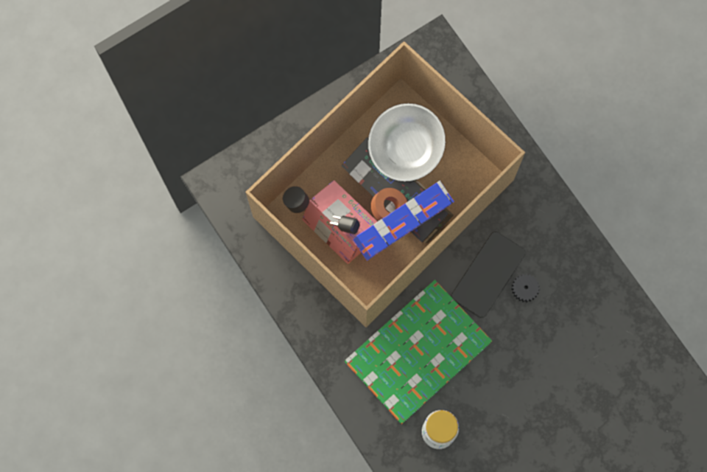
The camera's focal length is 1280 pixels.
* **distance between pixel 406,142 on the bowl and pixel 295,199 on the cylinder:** 0.23 meters
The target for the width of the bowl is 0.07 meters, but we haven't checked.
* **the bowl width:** 0.14 meters
